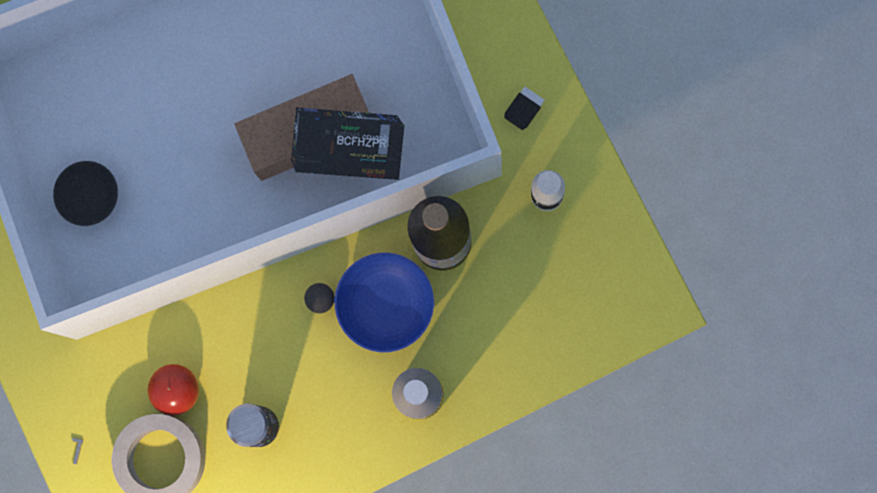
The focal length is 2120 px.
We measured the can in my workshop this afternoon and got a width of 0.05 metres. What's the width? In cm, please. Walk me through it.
Physical span = 5.0 cm, as given
No estimate is needed, so the answer is 5.0 cm.
